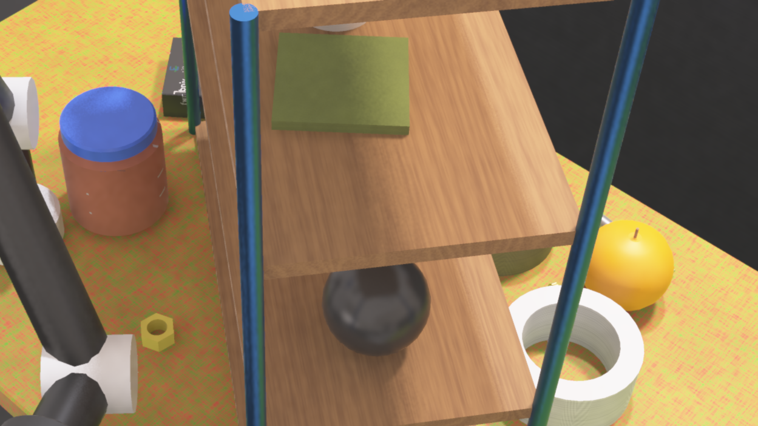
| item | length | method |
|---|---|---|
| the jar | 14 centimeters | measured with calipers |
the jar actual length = 14 centimeters
